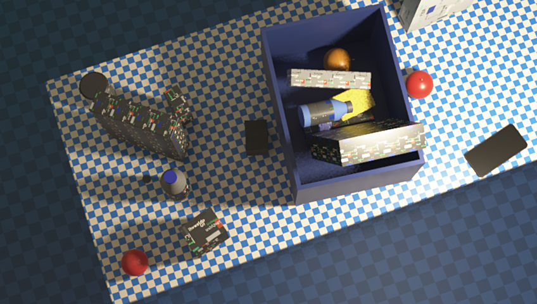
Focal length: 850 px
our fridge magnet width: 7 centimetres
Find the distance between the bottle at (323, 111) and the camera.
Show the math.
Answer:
True size ≈ 5.1 cm
Endpoints: (323, 101), (328, 122)
Size in pixels = √((328 − 323)² + (122 − 101)²) = 22 px
Depth = focal length × true size ÷ size in pixels = 850 × 5.1 ÷ 22 = 197.0 cm
